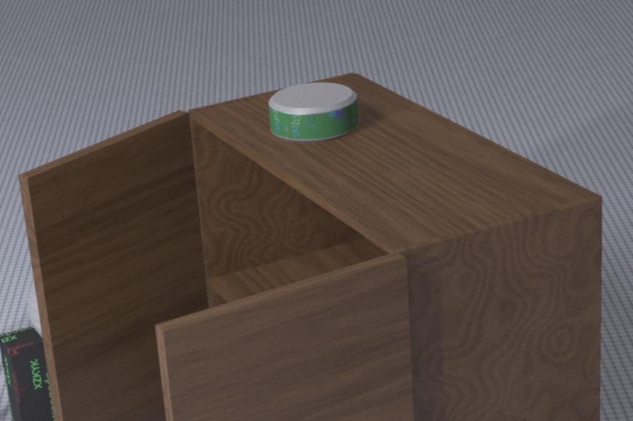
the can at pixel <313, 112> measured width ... 0.08 metres.
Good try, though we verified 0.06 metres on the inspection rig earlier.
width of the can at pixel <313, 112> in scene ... 0.06 metres.
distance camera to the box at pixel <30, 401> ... 1.25 metres.
